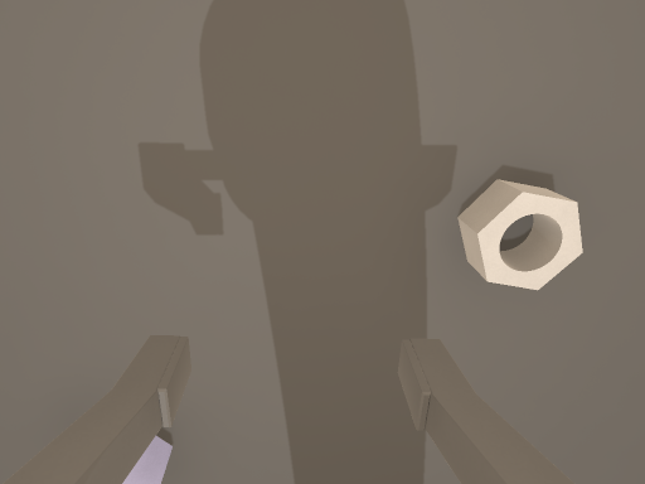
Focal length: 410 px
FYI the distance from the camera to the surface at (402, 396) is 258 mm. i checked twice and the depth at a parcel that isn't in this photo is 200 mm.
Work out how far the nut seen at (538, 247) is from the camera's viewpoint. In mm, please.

212

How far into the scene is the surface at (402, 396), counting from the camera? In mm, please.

258

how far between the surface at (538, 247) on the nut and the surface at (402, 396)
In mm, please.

119

